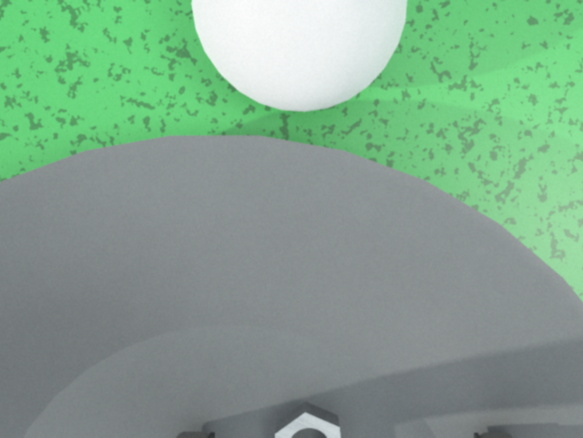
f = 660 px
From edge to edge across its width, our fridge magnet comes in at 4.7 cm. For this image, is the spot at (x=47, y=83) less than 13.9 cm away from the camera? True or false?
False
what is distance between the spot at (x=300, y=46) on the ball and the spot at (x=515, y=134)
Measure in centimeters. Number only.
7.1
